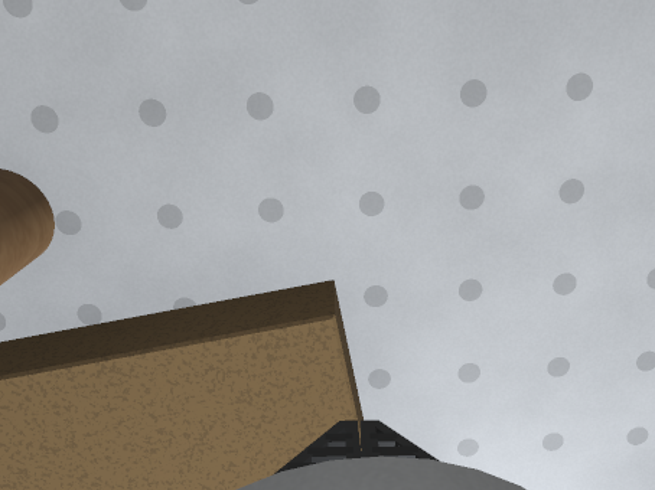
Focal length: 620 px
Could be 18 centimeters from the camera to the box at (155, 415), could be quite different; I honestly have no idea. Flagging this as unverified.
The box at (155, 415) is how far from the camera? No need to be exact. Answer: 15 centimeters
